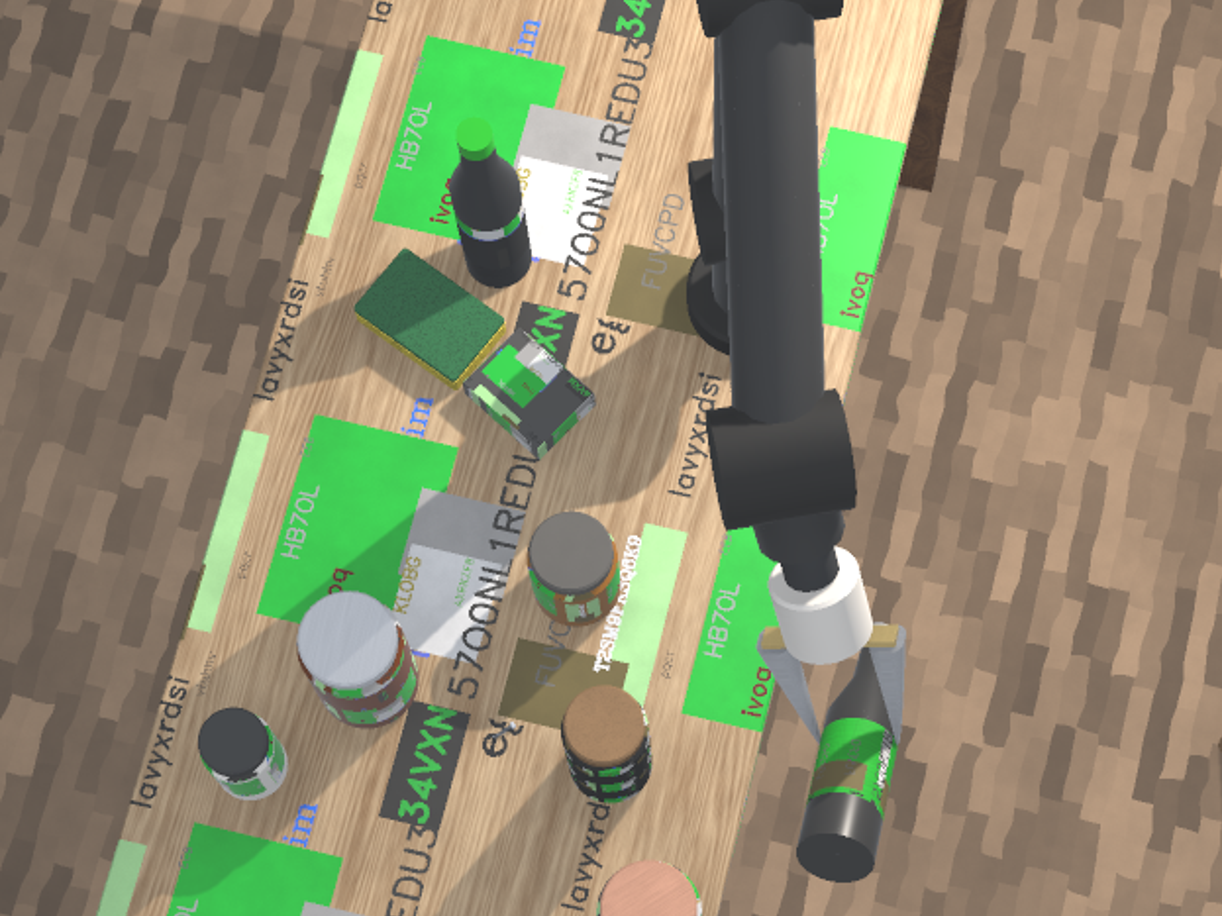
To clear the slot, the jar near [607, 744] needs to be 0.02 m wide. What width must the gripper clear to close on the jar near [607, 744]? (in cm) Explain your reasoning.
Depth: about 199.8 cm
Opposite edges: (566, 754), (647, 734)
Size in pixels = sqrt((647 - 566)^2 + (754 - 734)^2) = 83 px
Focal length: about 2480 px
Physical size = depth * size in pixels / focal length = 199.8 * 83 / 2480 = 6.7 cm
